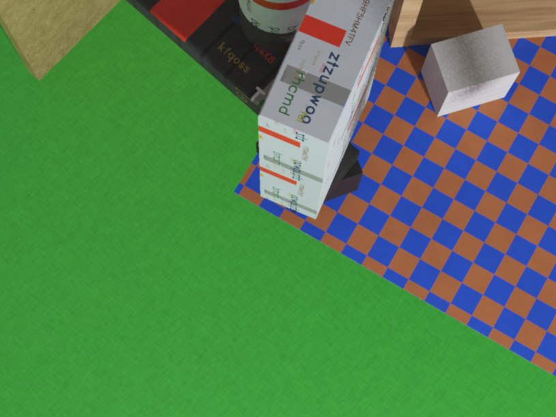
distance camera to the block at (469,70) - 0.79 m
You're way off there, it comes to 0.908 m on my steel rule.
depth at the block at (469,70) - 0.908 m
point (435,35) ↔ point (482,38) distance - 0.06 m
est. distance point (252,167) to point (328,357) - 0.85 m
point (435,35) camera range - 0.965 m
